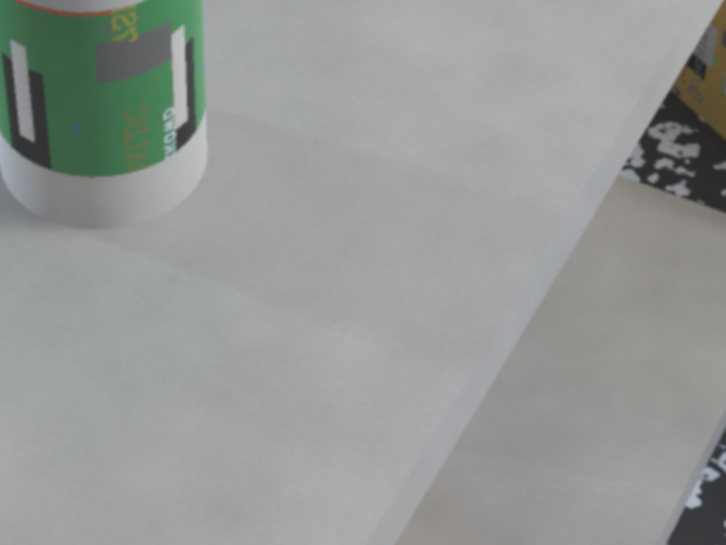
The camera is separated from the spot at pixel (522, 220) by 0.504 m.
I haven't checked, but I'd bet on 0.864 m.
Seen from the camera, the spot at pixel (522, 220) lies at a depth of 0.504 m.
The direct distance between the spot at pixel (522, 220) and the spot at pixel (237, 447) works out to 0.082 m.
